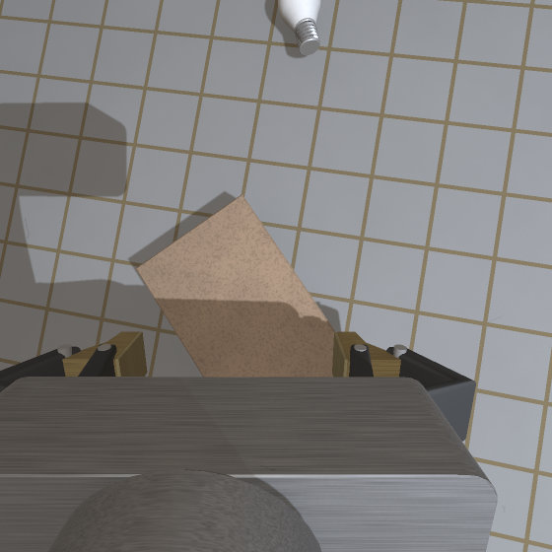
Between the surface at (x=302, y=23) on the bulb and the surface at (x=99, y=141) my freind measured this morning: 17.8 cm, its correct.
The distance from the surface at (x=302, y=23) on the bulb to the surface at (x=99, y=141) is 17.8 cm.
